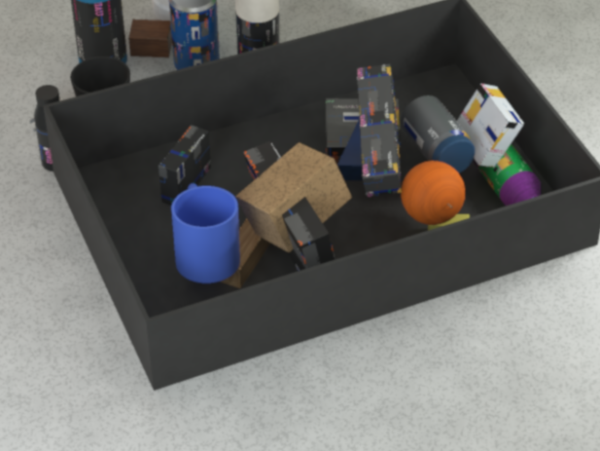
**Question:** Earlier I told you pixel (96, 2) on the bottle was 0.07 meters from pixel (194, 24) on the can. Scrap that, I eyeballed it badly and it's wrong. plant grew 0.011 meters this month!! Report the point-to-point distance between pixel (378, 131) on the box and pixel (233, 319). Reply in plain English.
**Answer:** 0.33 meters

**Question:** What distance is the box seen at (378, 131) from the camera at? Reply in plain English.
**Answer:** 2 meters or so.

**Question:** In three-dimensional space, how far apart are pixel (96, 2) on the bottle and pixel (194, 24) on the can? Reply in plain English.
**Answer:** About 0.13 meters apart.

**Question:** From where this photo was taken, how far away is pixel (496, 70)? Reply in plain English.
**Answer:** About 2.15 meters.

